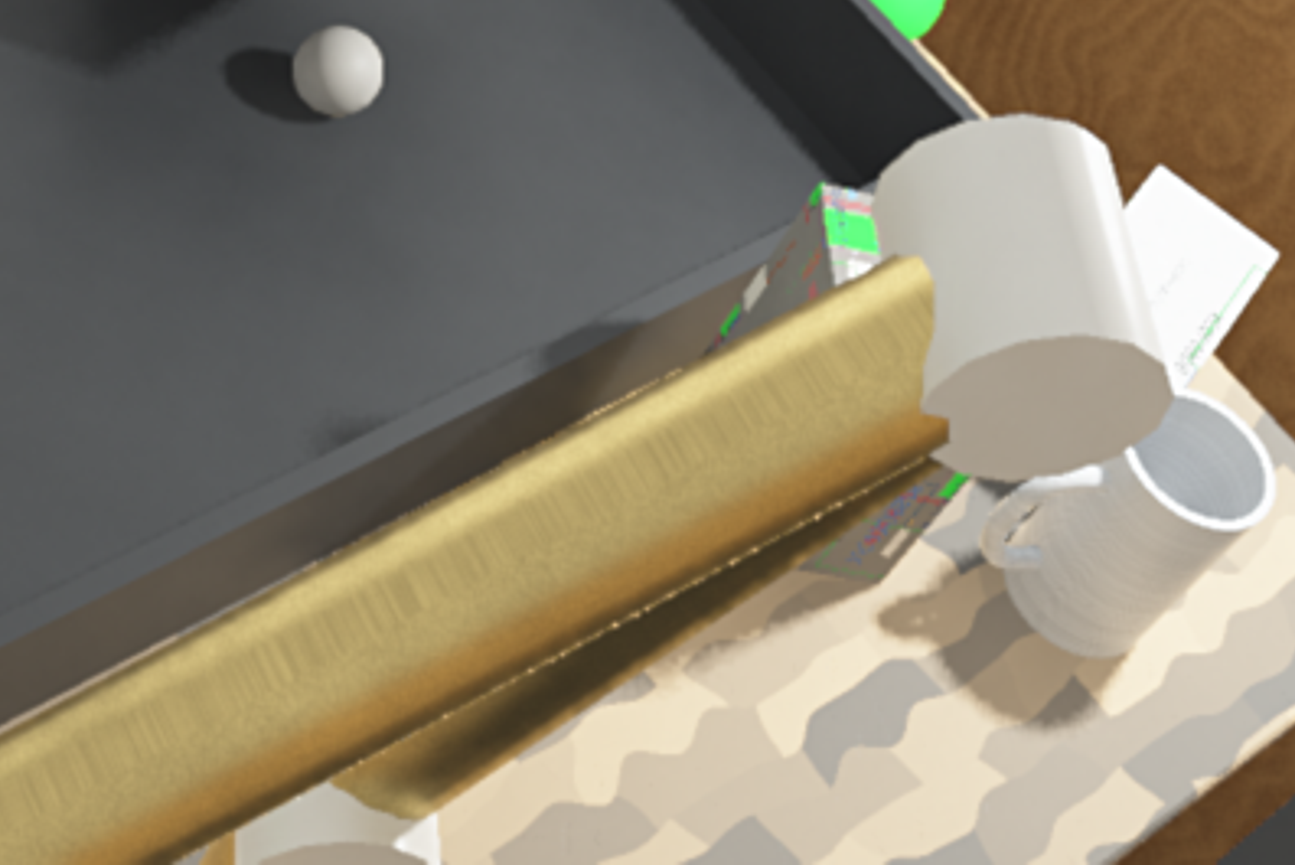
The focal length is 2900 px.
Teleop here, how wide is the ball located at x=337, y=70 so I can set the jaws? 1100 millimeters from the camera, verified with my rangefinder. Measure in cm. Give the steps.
Distance: about 110.0 cm (from the question)
Endpoints: (295, 70), (380, 70)
Size in the image = 380 - 295 = 85 px
Actual size = distance * size in the image / focal length = 110.0 * 85 / 2900 = 3.2 cm
